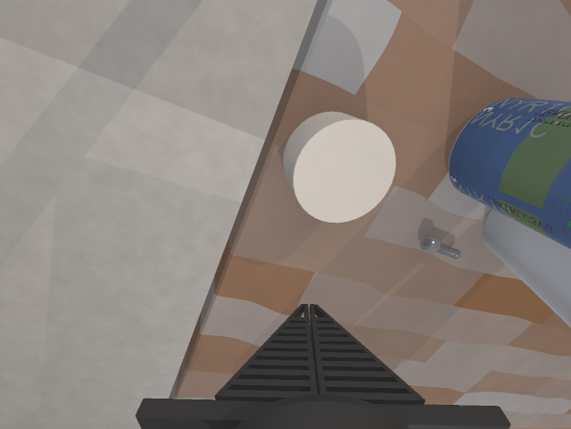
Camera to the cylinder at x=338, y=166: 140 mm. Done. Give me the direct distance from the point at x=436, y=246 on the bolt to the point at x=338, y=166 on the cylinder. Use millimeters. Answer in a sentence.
The distance from the point at x=436, y=246 on the bolt to the point at x=338, y=166 on the cylinder is 122 mm.
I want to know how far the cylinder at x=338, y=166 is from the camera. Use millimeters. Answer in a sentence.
The depth of the cylinder at x=338, y=166 is 140 mm.
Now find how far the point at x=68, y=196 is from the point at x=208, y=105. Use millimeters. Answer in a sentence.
Measured point to point, the point at x=208, y=105 and the point at x=68, y=196 are 487 mm apart.
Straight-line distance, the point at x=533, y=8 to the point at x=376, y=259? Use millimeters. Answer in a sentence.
The Euclidean distance from the point at x=533, y=8 to the point at x=376, y=259 measures 181 mm.
